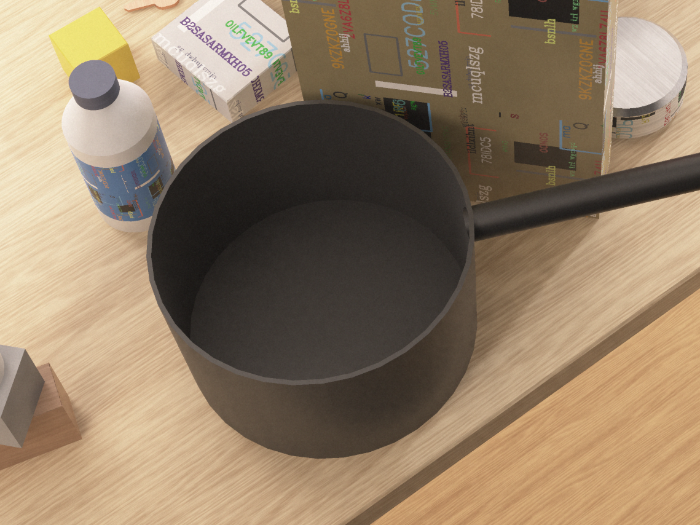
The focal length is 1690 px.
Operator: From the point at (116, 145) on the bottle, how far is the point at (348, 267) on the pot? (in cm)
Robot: The point at (116, 145) on the bottle and the point at (348, 267) on the pot are 17.6 centimeters apart.
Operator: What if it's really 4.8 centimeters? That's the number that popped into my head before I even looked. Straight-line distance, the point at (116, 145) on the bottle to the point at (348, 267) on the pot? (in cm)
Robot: In the real scene, the point at (116, 145) on the bottle and the point at (348, 267) on the pot are separated by 17.6 centimeters, point to point.
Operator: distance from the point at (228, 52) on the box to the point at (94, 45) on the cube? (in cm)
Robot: Measured in 3D, the distance from the point at (228, 52) on the box to the point at (94, 45) on the cube is 9.5 centimeters.
